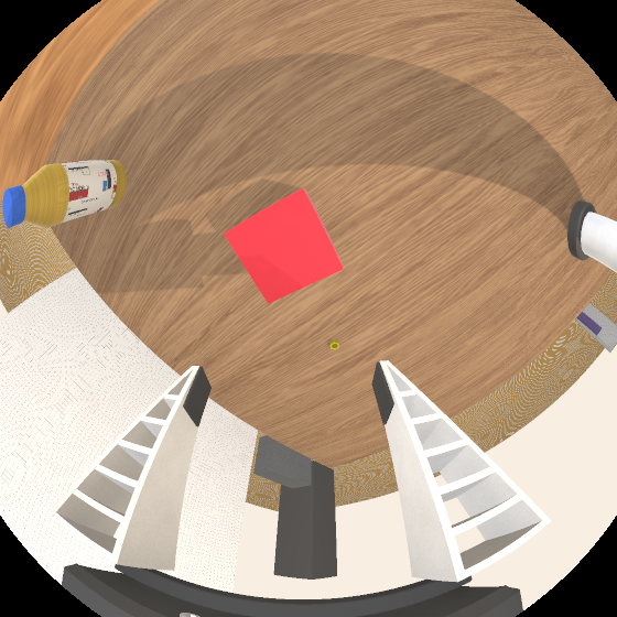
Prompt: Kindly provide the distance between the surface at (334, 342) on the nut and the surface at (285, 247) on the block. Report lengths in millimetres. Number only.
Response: 131

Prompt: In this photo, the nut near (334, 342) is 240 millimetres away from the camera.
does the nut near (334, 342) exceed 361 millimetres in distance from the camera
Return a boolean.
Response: False

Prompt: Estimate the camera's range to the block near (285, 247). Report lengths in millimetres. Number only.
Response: 140

